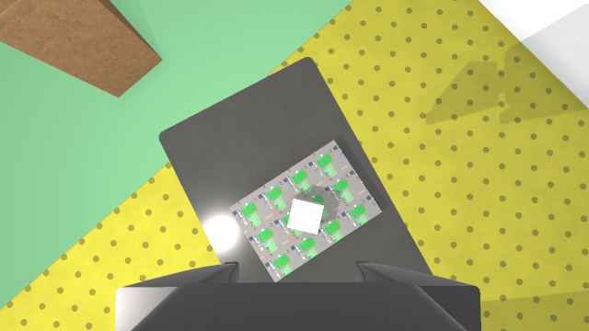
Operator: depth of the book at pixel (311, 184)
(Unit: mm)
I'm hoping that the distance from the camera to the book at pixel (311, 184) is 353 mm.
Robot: Approx. 454 mm
